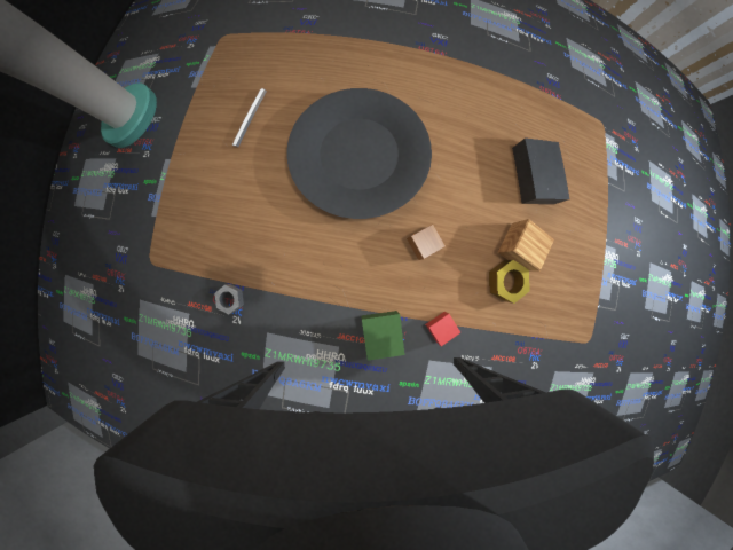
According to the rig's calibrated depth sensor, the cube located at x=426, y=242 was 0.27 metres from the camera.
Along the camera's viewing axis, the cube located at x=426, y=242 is 0.27 metres out.
